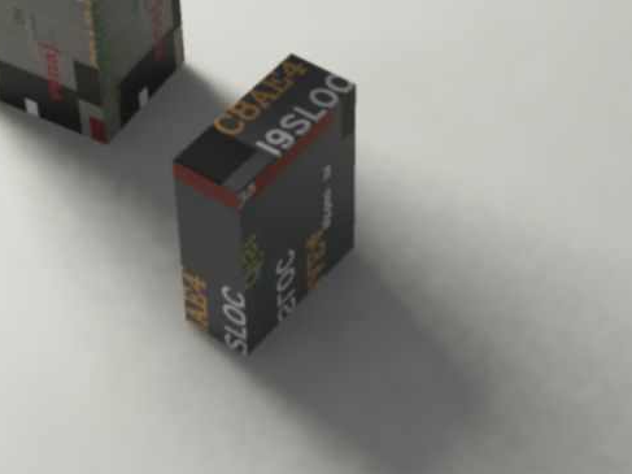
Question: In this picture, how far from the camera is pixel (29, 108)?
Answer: About 82.2 cm.

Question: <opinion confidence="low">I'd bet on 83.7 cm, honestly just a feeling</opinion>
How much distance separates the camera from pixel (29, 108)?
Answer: About 82.2 cm.

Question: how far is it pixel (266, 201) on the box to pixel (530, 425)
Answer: About 12.8 cm.

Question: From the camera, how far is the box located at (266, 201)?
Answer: About 68.8 cm.

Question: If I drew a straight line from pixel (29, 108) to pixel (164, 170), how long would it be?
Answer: About 6.9 cm.

